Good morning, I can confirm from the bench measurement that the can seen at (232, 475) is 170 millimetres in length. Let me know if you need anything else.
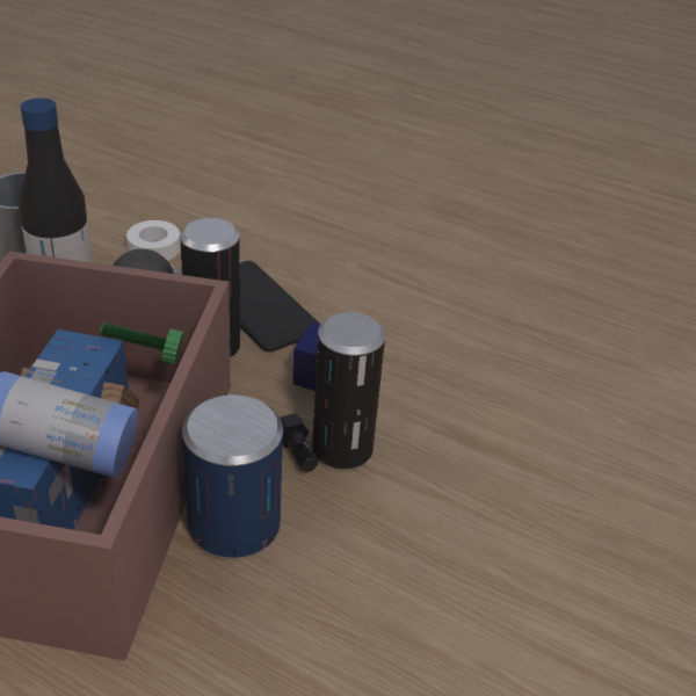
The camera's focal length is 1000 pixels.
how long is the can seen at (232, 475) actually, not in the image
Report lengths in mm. 170 millimetres.
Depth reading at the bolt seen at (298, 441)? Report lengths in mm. It's 1155 millimetres away.
